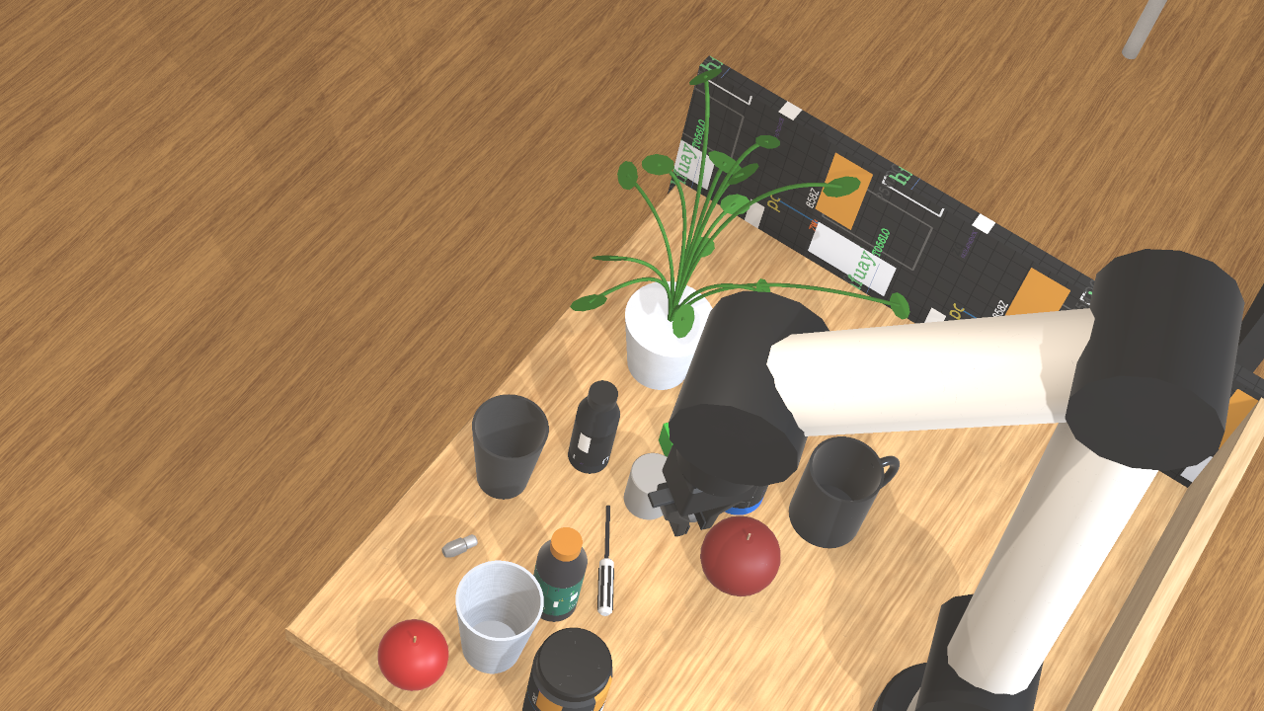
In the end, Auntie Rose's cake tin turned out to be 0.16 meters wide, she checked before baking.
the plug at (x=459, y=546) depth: 1.8 meters
